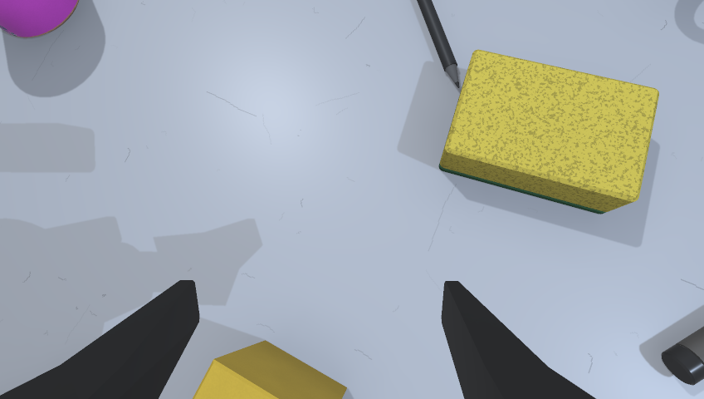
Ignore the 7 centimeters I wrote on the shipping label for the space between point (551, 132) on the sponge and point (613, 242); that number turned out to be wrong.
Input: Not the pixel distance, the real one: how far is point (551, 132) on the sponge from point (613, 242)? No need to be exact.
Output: Roughly 8 centimeters.
